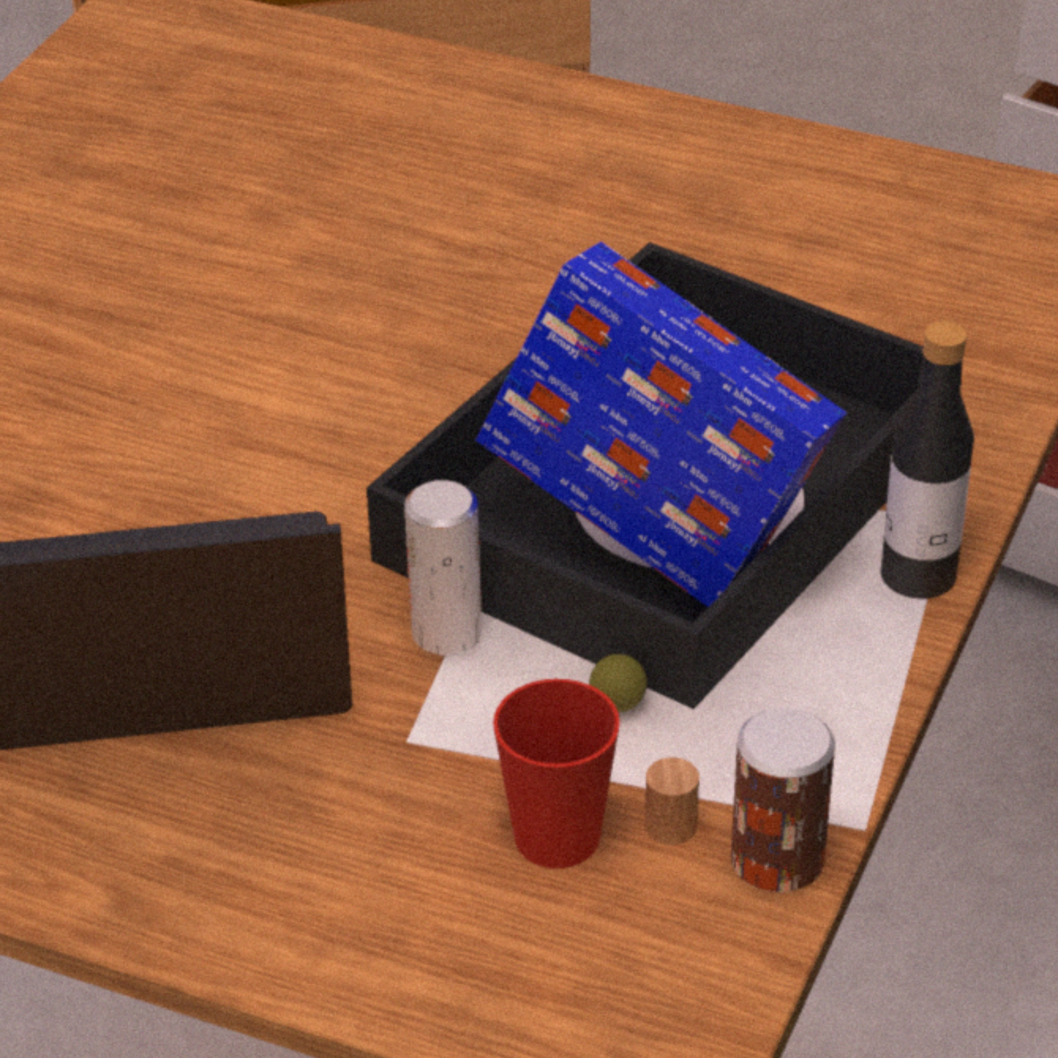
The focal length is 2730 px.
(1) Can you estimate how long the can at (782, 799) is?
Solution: 0.13 metres
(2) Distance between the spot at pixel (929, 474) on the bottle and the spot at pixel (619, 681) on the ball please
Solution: 0.28 metres
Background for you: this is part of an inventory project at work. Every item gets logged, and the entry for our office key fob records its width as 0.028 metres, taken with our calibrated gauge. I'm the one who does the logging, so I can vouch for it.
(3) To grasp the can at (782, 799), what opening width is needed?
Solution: 0.06 metres
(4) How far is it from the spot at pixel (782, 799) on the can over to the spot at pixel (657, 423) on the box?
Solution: 0.34 metres
